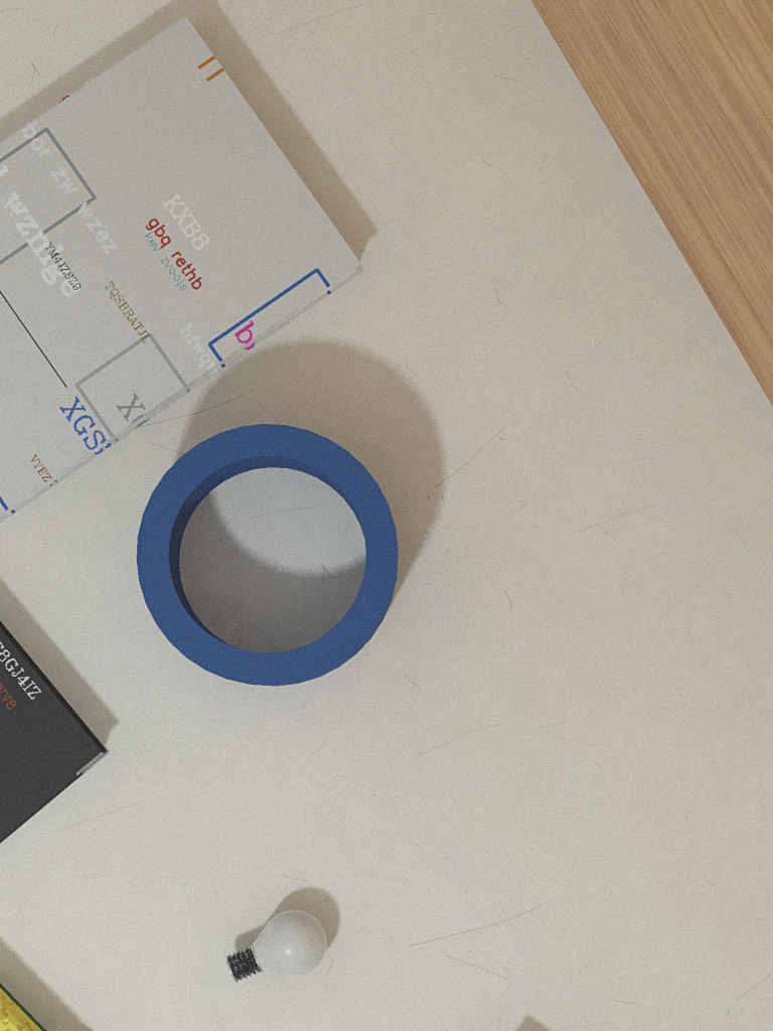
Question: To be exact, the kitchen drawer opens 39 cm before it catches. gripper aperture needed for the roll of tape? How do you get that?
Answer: Distance from the camera: about 95.5 cm
Opposite edges: (136, 548), (397, 561)
Span in pixels = sqrt((397 - 136)^2 + (561 - 548)^2) = 261 px
Focal length: about 2480 px
Real span = distance from the camera * span in pixels / focal length = 95.5 * 261 / 2480 = 10.1 cm
